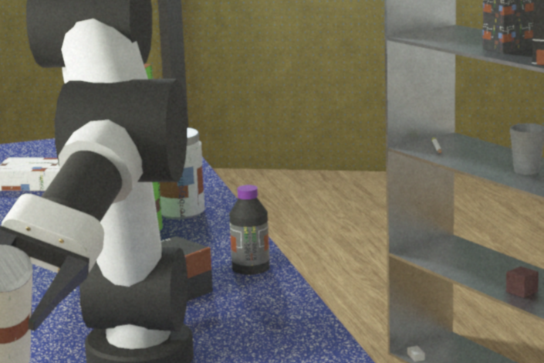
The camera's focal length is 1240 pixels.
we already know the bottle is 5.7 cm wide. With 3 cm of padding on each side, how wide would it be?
That would be 11.7 cm.

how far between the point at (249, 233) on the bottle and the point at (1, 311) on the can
83.8 cm

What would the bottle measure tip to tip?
13.6 cm.

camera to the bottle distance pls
The camera is 186.5 cm from the bottle.

